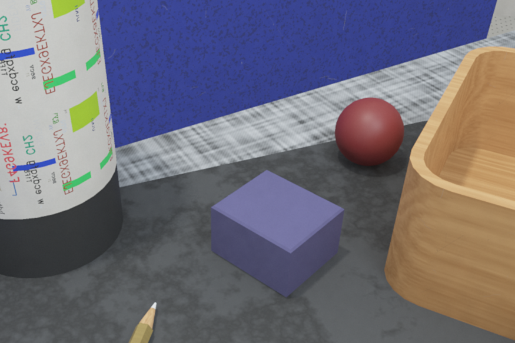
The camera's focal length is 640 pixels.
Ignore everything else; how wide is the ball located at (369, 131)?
roughly 4.1 cm
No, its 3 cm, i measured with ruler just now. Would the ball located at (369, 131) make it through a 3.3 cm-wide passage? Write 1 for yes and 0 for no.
1
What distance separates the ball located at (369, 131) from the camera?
roughly 28 cm
